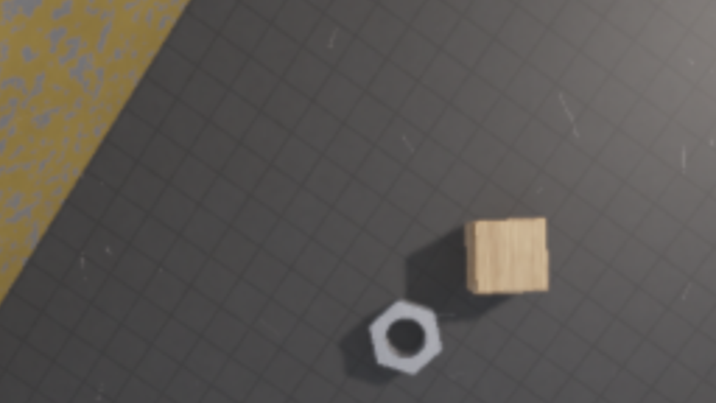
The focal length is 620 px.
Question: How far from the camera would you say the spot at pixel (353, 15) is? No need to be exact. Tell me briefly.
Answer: The spot at pixel (353, 15) sits about 0.39 metres away.

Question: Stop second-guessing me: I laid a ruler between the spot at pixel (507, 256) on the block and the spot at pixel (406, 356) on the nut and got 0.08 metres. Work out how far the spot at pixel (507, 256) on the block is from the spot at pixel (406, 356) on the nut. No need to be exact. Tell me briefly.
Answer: 0.08 metres, as you mentioned.

